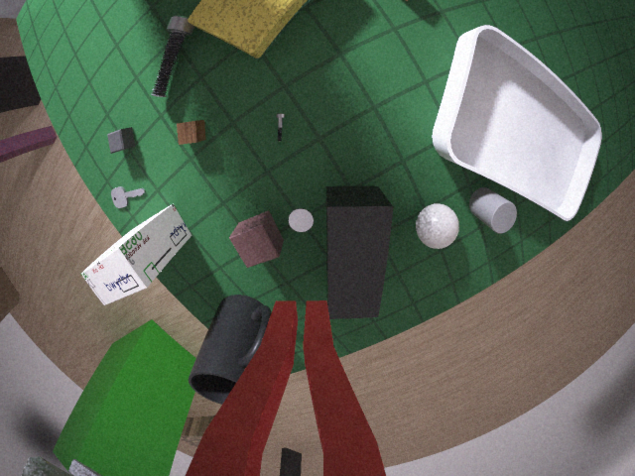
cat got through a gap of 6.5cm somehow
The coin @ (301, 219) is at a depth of 24.6cm.
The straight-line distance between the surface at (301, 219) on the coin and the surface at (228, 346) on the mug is 14.3cm.
